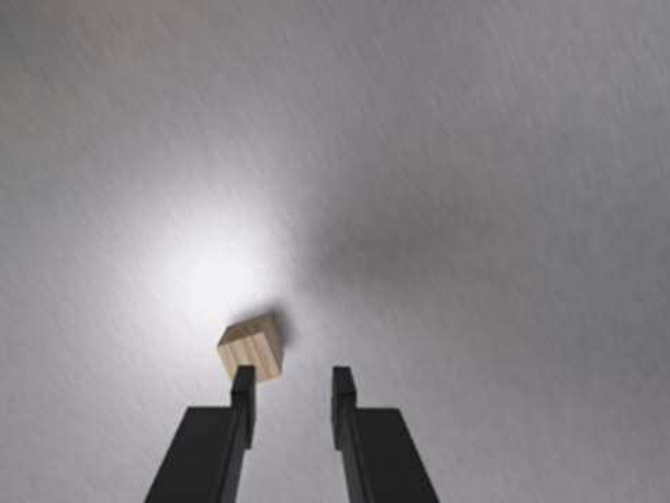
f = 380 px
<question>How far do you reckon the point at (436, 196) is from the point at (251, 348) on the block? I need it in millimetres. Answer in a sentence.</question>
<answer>It comes to 121mm.</answer>
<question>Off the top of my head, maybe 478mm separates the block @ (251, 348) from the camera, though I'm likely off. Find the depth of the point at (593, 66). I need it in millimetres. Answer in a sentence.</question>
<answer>The point at (593, 66) sits about 193mm away.</answer>
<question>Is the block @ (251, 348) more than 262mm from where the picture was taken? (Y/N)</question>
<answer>N</answer>
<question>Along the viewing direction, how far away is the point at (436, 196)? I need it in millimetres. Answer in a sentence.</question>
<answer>I'd estimate 201mm.</answer>
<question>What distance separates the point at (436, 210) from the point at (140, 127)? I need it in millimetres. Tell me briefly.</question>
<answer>157mm or so.</answer>
